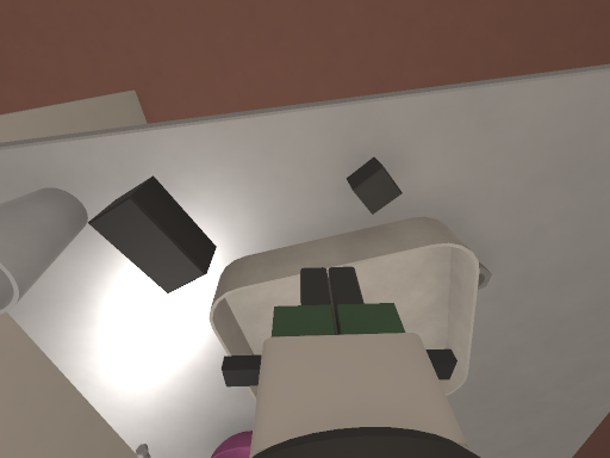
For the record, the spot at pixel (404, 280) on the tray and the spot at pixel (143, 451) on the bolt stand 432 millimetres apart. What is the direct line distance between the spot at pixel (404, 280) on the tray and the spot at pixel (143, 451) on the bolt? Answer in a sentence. Measured in 3D, the distance from the spot at pixel (404, 280) on the tray to the spot at pixel (143, 451) on the bolt is 432 millimetres.
